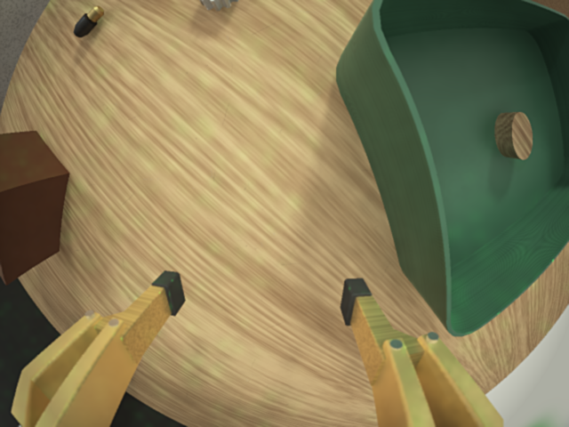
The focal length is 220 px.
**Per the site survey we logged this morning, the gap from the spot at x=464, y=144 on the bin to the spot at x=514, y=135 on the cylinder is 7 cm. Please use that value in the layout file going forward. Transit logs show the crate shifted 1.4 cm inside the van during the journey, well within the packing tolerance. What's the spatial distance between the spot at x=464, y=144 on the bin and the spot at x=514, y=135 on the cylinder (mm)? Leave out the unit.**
70

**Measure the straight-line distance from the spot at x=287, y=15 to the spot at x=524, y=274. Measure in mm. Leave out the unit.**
349

